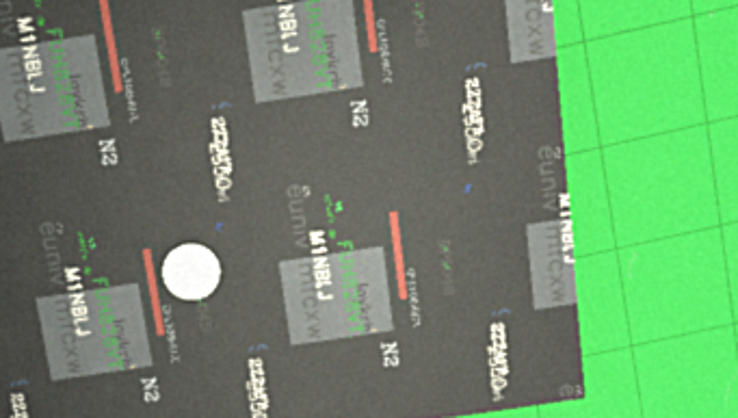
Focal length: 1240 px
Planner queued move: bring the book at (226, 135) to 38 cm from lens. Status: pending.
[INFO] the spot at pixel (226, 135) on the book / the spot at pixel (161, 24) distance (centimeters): 4
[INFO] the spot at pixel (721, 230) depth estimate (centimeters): 45
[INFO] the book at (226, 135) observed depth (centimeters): 40
